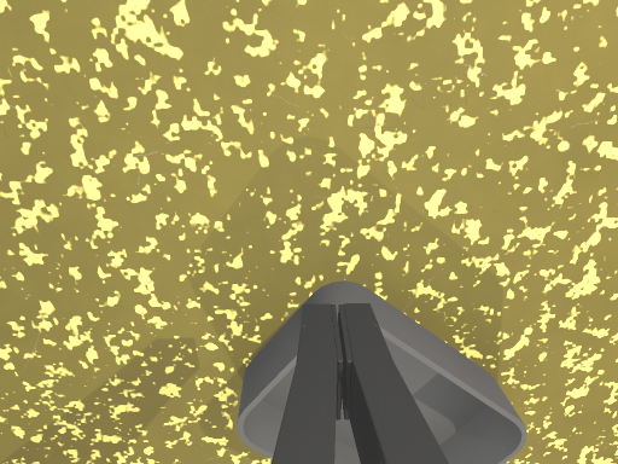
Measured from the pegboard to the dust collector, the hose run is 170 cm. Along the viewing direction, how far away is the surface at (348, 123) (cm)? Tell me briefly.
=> Maybe 19.5 cm.
